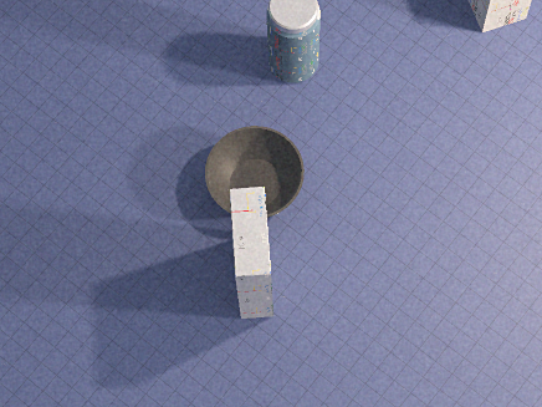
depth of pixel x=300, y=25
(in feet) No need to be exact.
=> 6
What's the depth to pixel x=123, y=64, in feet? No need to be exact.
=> 6
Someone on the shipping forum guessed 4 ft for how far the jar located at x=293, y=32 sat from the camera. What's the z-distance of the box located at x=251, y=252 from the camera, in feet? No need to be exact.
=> 5
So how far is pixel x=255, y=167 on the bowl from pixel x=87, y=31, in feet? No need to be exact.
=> 1
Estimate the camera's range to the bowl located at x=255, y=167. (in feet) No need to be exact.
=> 6
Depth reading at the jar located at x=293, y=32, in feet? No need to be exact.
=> 6
